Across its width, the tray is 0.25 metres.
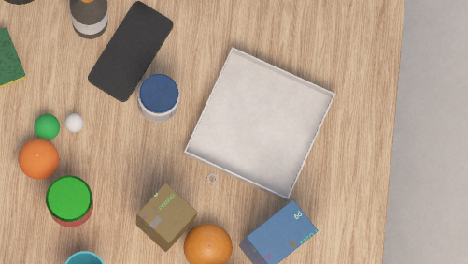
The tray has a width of 0.25 metres.
